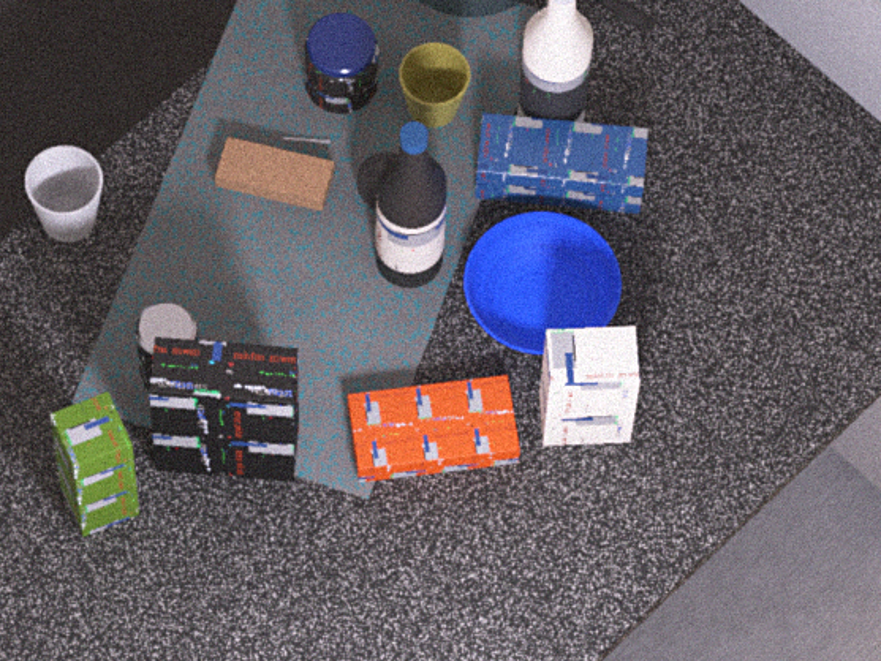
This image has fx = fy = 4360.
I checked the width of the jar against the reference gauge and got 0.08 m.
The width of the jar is 0.08 m.
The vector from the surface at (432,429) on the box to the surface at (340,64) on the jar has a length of 0.43 m.
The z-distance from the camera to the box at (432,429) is 4.66 m.
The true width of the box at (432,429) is 0.1 m.
